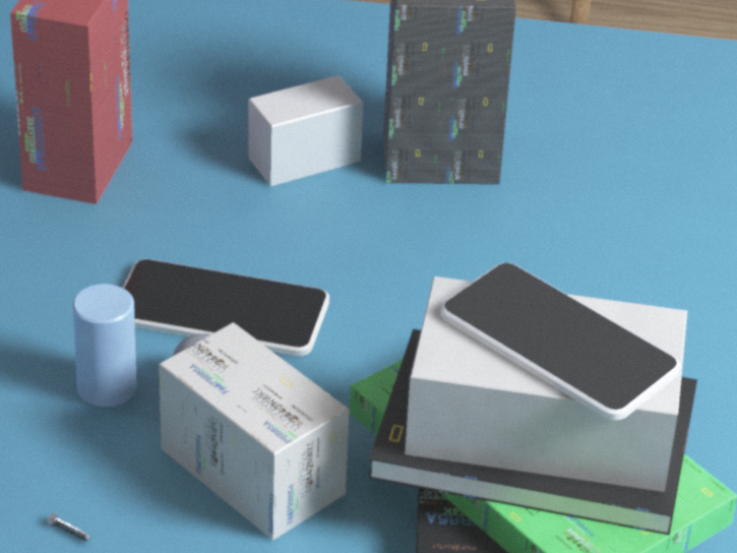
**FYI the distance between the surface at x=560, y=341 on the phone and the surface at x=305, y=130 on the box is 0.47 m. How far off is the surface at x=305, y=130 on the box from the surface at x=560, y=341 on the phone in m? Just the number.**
0.47

